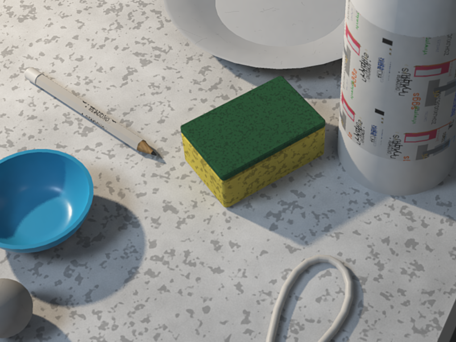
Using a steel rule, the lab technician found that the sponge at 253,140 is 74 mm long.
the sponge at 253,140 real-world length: 74 mm.
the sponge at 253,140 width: 51 mm.
